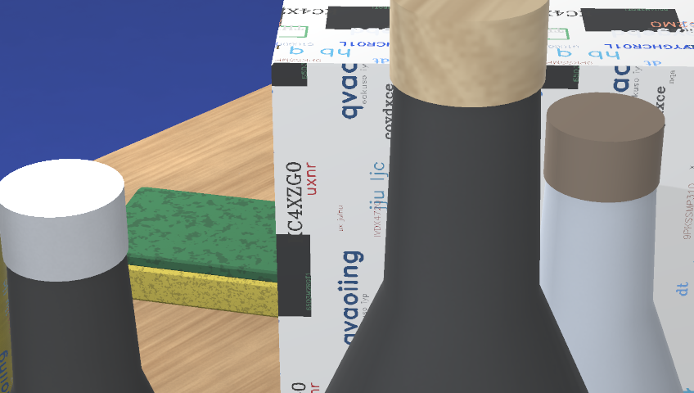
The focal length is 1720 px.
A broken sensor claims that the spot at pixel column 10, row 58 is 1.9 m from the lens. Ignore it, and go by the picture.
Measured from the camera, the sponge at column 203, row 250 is 0.797 m away.
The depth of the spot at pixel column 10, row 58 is 2.806 m.
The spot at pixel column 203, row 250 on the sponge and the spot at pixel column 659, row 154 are 0.391 m apart.
